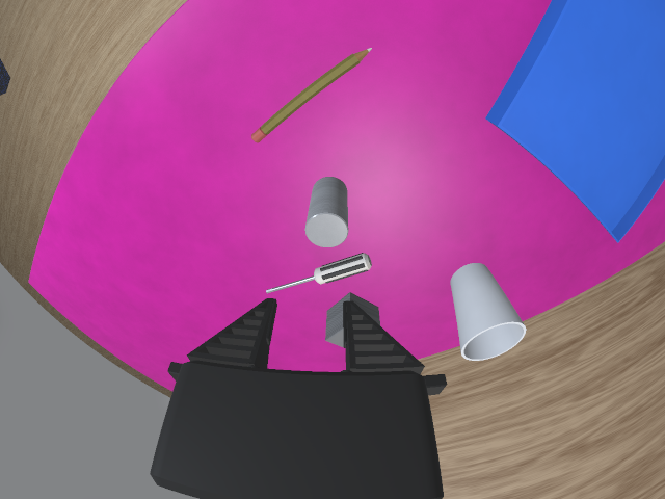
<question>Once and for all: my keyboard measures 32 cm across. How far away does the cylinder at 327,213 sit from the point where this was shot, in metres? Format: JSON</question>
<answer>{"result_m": 0.199}</answer>
